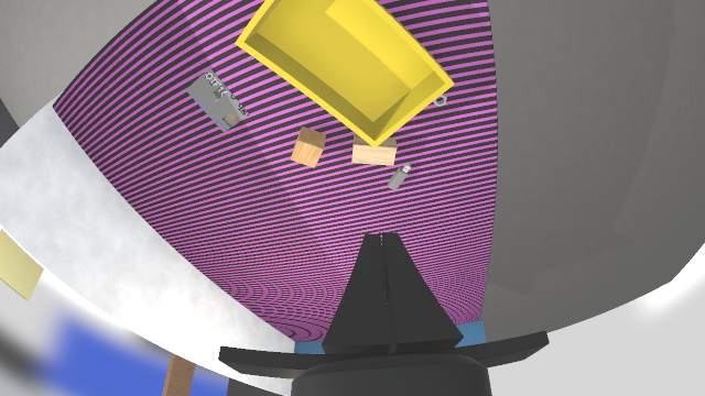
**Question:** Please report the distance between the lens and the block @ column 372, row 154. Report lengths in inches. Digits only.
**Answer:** 15.3

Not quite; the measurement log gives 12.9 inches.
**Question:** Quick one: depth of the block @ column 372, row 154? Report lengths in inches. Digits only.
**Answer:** 12.9

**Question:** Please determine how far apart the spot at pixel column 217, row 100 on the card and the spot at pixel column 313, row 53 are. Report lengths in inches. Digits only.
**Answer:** 4.9

